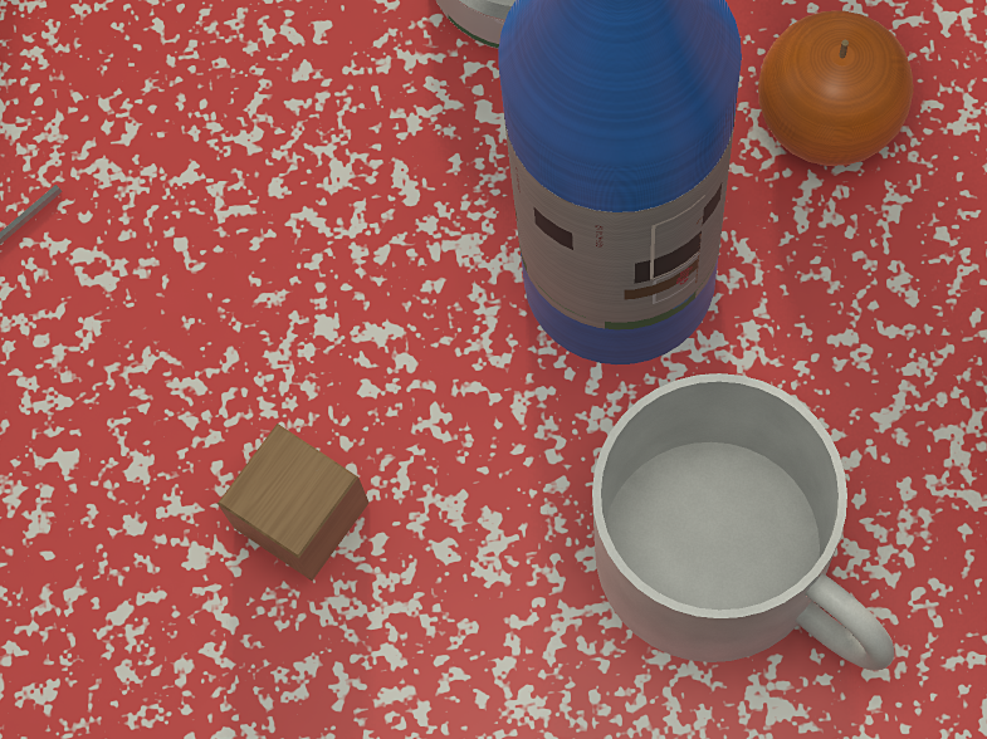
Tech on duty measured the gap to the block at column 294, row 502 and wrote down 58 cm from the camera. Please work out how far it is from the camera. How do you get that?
Depth = 58.0 cm (given)
No estimate is needed, so the answer is 58.0 cm.
